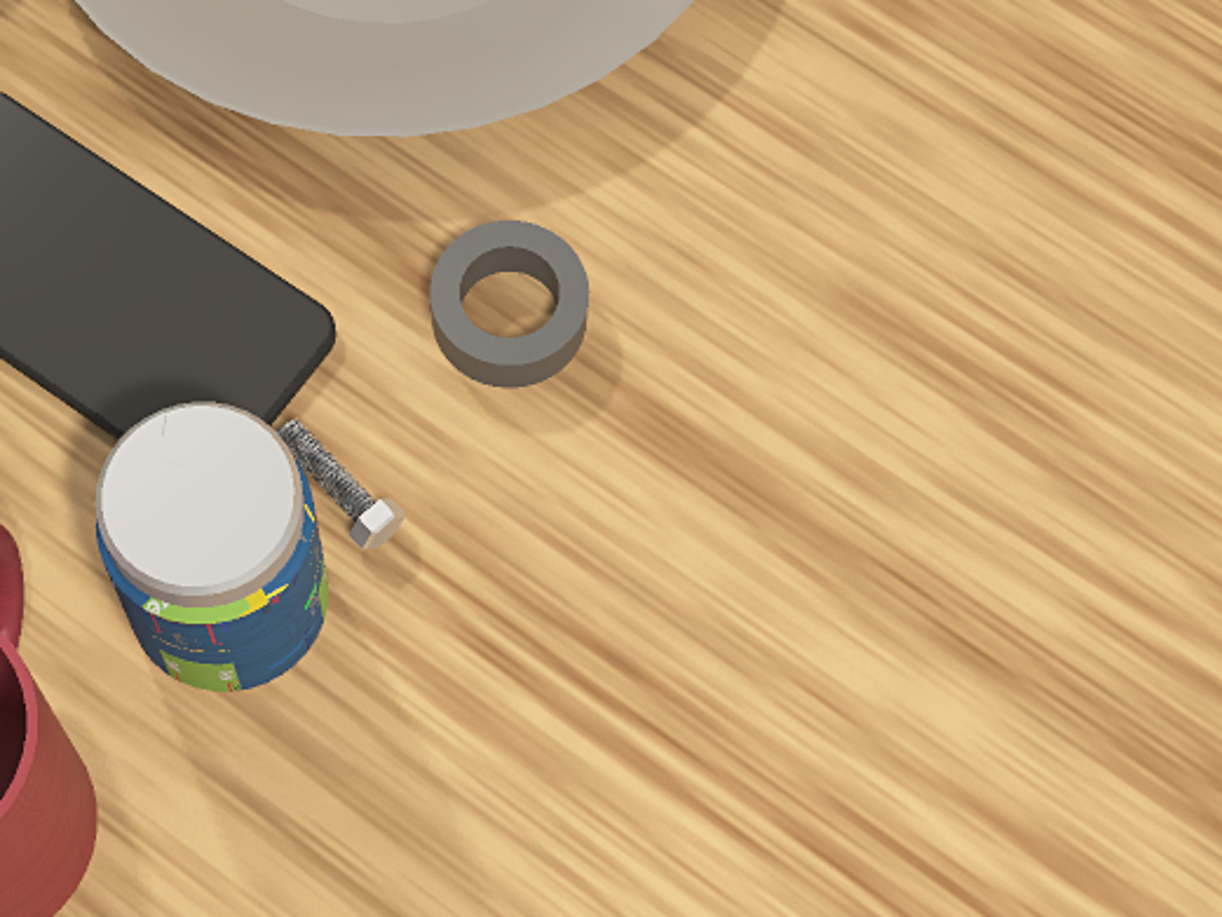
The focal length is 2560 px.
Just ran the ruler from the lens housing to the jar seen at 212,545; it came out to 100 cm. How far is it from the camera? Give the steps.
Distance from the camera = 100.0 cm (from the question)
No estimate is needed, so the answer is 100.0 cm.
